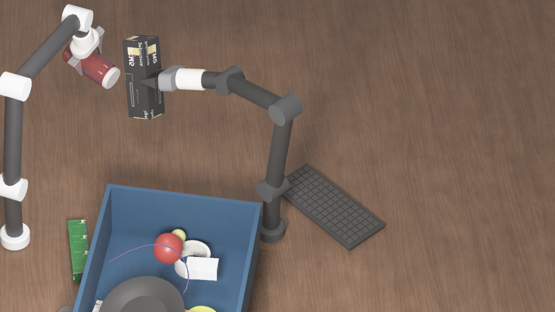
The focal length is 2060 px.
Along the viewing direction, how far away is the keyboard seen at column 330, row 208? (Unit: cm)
545

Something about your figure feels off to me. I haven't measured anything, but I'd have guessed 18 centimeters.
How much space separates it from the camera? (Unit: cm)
545

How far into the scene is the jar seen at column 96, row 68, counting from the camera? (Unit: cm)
552

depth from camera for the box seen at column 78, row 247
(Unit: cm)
529

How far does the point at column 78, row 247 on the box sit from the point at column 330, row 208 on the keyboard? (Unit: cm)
68

